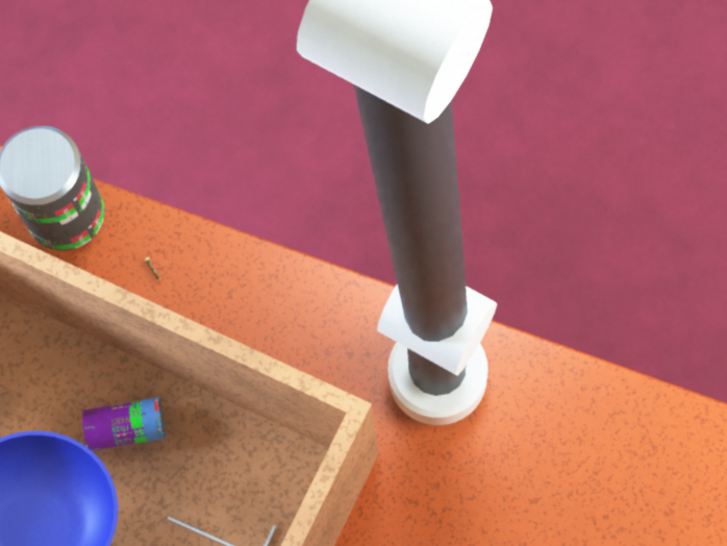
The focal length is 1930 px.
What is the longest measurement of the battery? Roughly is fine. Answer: 6 centimeters
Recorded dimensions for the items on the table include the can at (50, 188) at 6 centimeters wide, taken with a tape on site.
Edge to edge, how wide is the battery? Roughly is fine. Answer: 3 centimeters
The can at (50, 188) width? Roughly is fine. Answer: 6 centimeters
